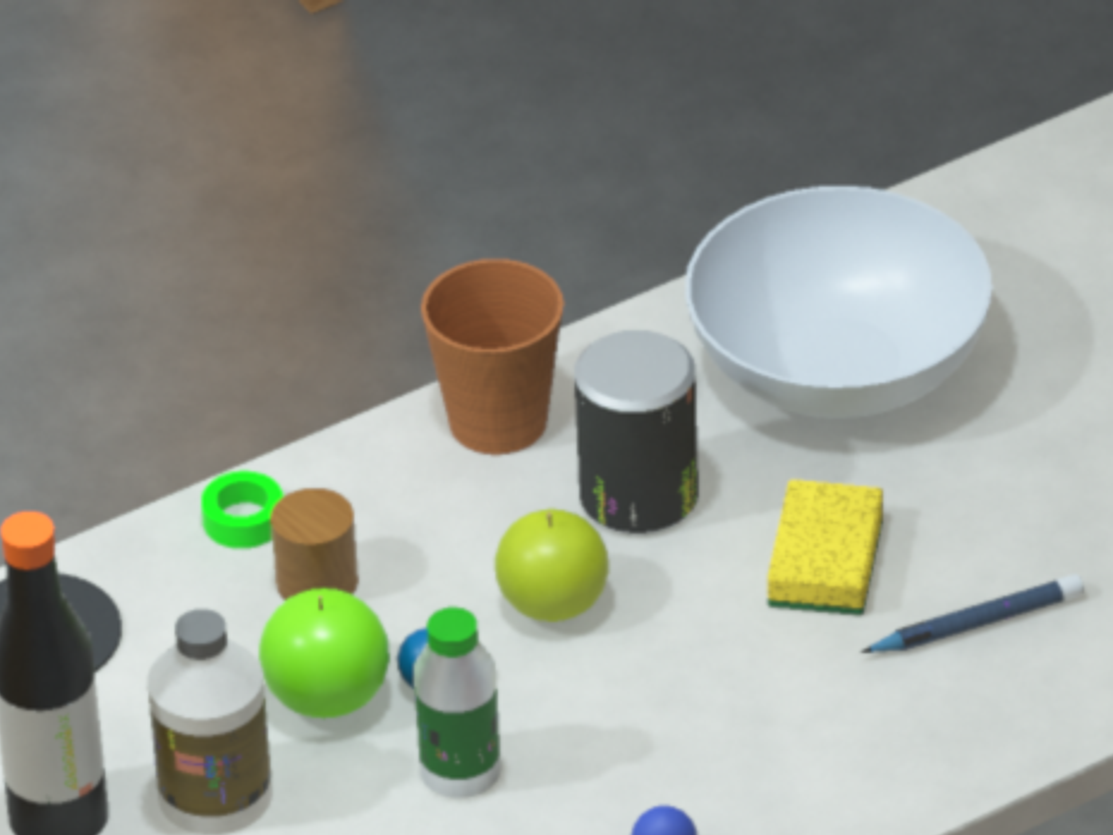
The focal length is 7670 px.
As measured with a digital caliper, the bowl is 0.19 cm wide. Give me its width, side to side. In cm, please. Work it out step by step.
0.19 cm can't be right, so I'll go by the picture.
Distance from the camera ≈ 481.4 cm
Endpoints: (688, 302), (987, 302)
Apparent span = 987 − 688 = 299 px
Actual span = distance from the camera × apparent span / focal length = 481.4 × 299 / 7670 = 18.8 cm
